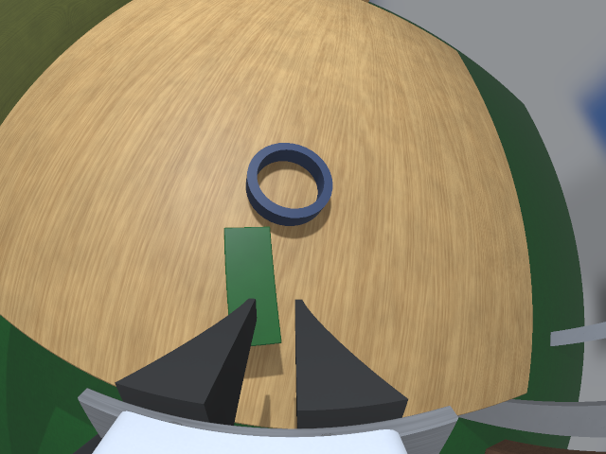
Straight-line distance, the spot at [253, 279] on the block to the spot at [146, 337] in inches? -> 5.1
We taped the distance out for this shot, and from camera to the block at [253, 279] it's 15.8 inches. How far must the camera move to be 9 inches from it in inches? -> 6.8
